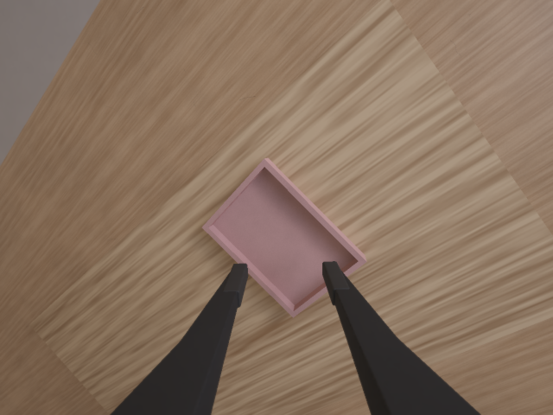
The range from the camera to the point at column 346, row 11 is 14.9 cm.
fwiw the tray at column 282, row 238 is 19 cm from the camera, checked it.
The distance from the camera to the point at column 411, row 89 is 15.3 cm.
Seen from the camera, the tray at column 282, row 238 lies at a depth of 19 cm.
